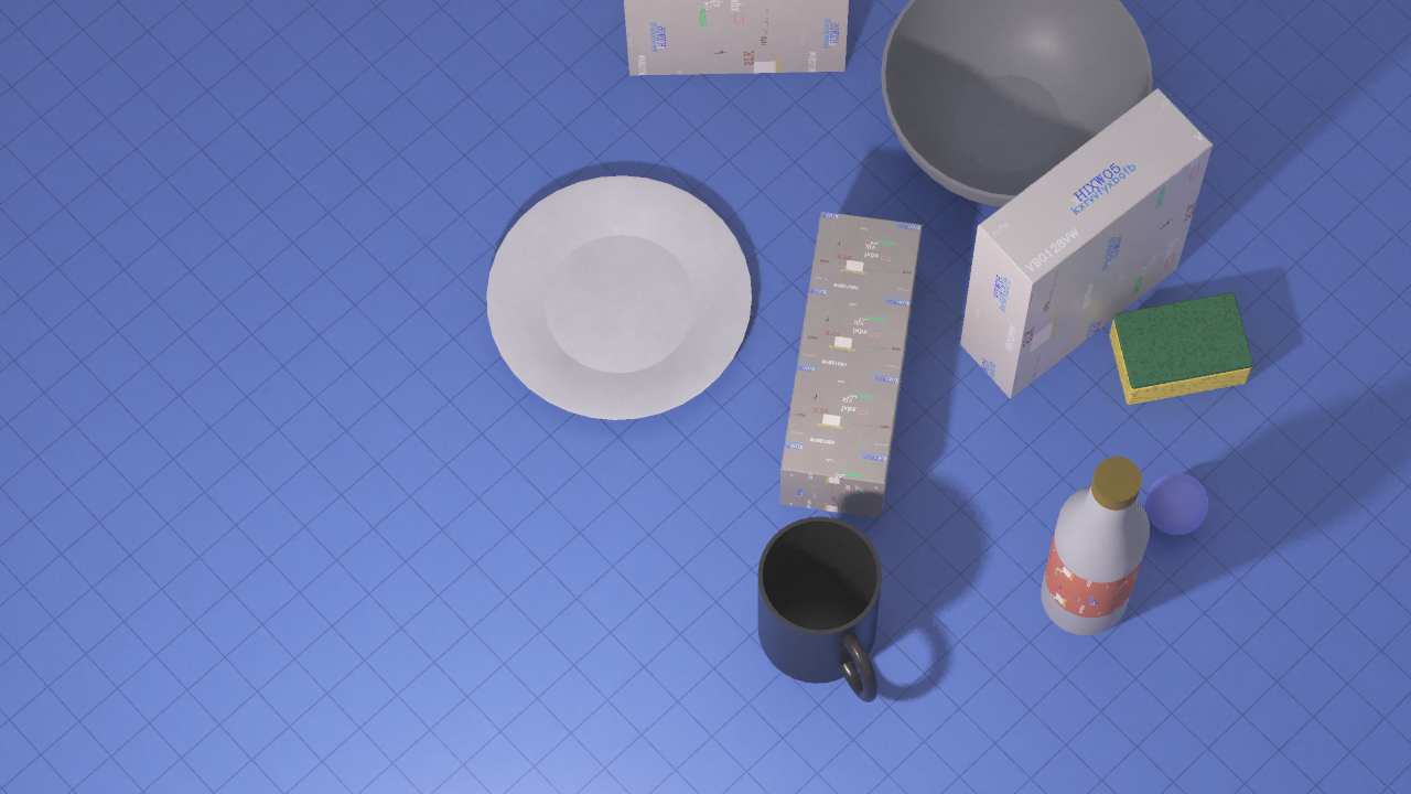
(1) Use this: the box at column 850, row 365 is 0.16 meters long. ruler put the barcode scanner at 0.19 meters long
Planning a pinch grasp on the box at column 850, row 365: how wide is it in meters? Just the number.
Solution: 0.06
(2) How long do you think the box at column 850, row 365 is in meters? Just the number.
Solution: 0.16
